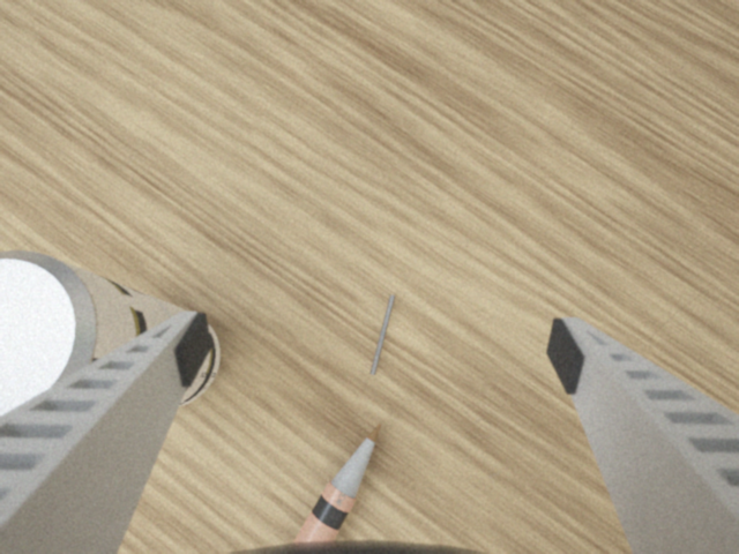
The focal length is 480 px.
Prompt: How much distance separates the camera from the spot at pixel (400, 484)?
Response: About 25.6 cm.

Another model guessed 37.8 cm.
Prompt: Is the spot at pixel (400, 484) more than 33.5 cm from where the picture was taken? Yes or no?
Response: No.

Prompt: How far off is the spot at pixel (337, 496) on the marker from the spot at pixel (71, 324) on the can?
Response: About 15.5 cm.

